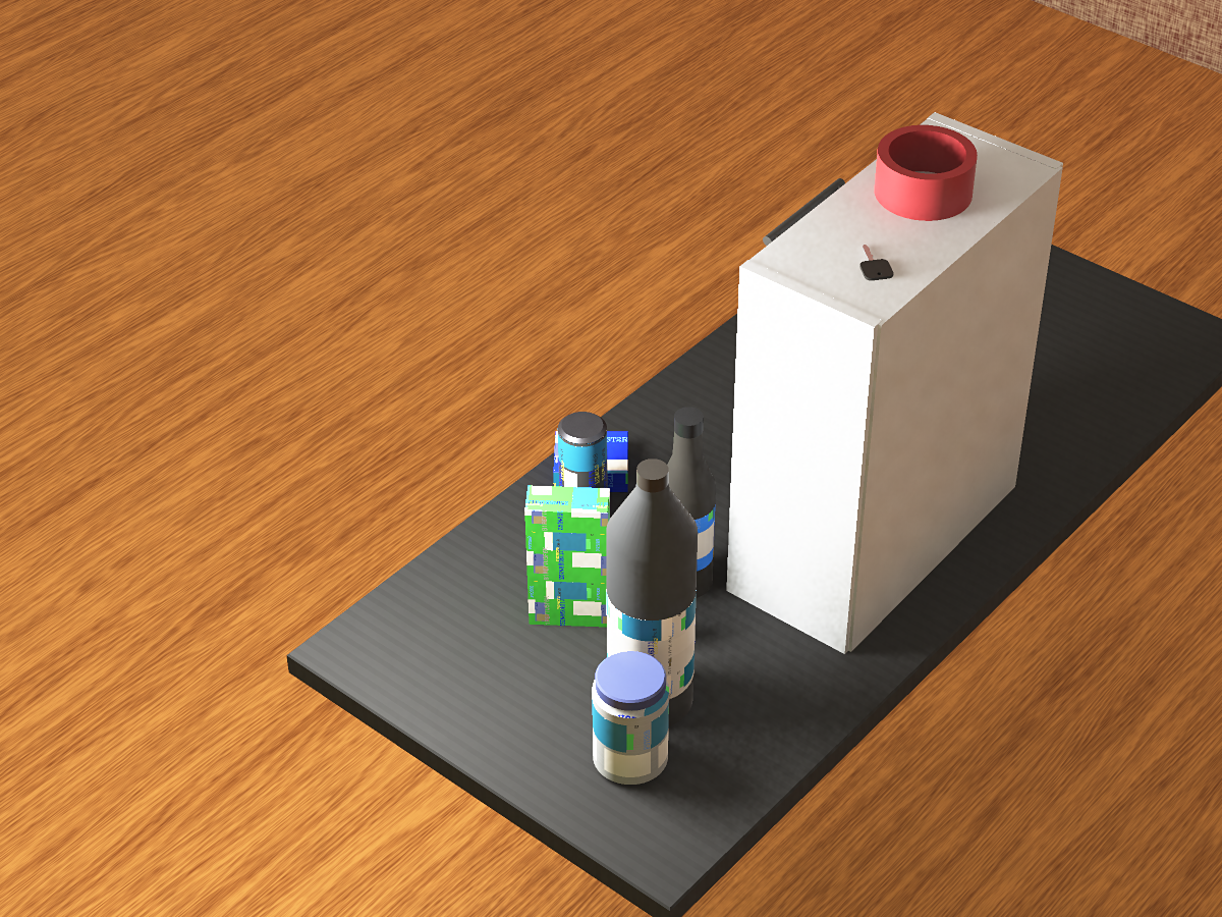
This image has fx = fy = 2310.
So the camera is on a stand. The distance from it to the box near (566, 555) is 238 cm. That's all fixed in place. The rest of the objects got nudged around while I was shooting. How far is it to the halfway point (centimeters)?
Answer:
119 cm
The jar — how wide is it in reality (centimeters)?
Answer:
7 cm
